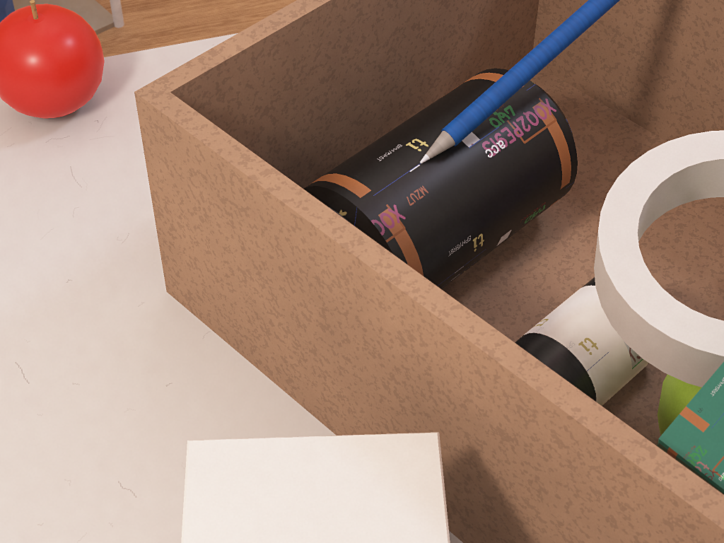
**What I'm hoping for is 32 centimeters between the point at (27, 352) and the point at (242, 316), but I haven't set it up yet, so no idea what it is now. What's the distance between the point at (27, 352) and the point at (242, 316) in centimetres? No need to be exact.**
About 10 centimeters

